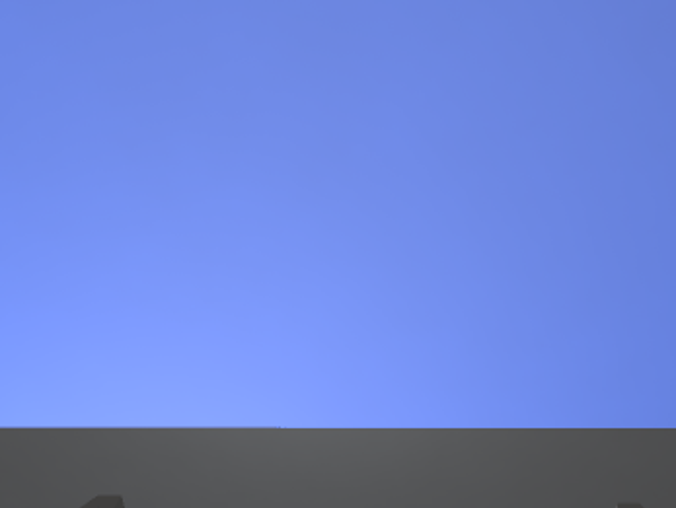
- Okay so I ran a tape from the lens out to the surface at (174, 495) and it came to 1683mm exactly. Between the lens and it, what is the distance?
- No need to estimate: it's 1683mm.
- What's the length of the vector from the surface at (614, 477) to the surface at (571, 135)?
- I get 1257mm.
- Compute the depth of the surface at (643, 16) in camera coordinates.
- Depth: 455mm.
